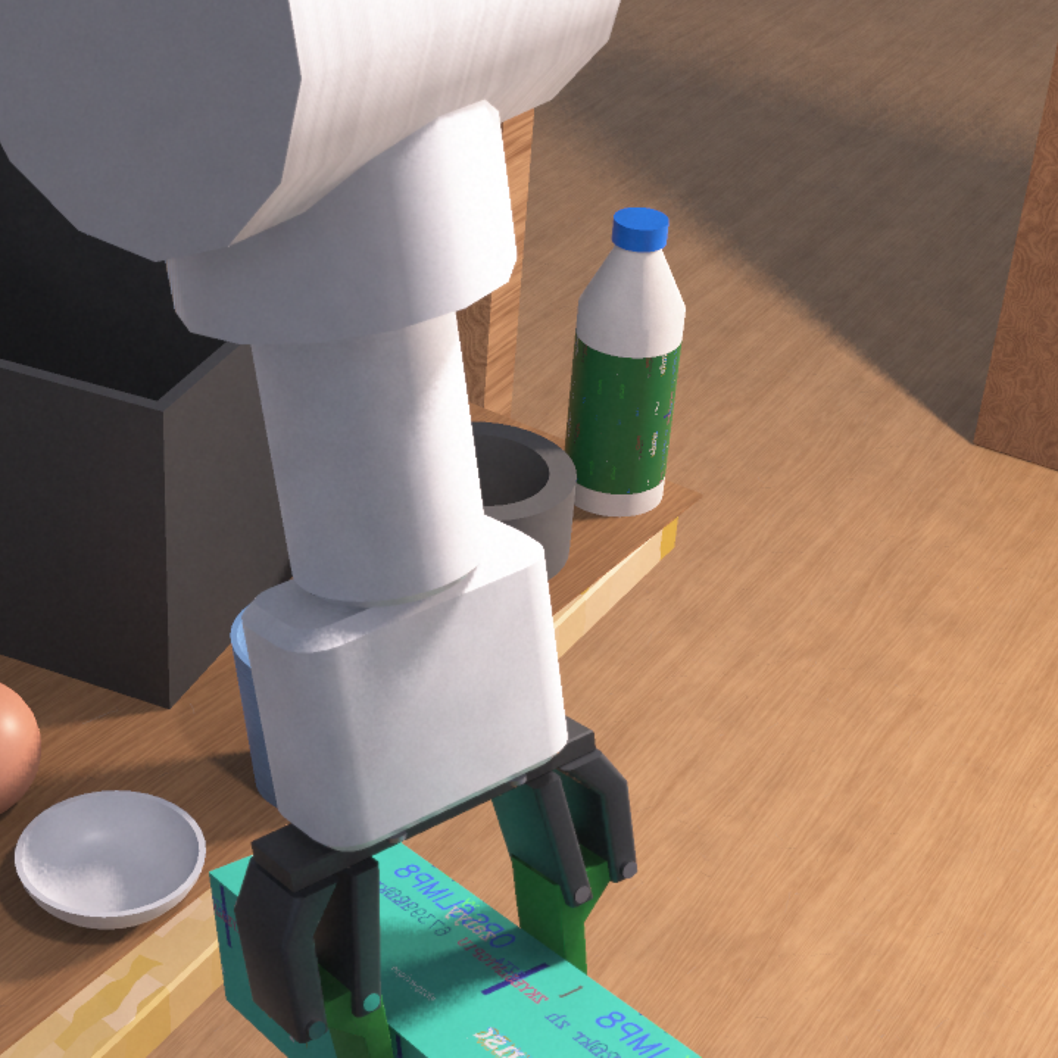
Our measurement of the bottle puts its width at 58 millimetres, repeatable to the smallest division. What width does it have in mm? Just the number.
58

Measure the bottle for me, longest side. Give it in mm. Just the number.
180

